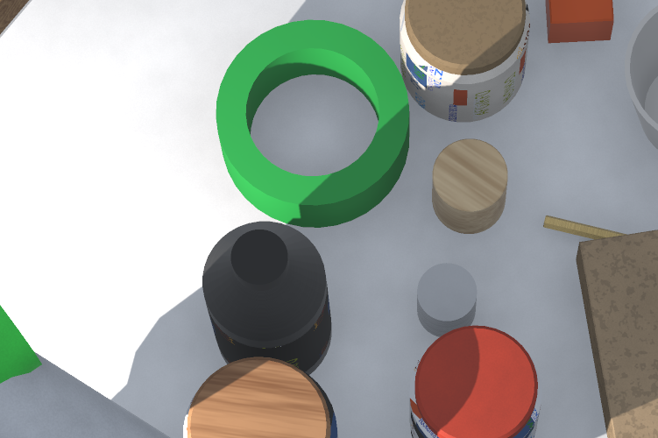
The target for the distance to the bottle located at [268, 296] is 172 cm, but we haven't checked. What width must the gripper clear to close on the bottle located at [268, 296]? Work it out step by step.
Depth ≈ 165.4 cm
Opposite edges: (206, 307), (326, 292)
Size in pixels = sqrt((326 - 206)^2 + (307 - 292)^2) = 121 px
Focal length ≈ 3070 px
True size = depth * size in pixels / focal length = 165.4 * 121 / 3070 = 6.5 cm
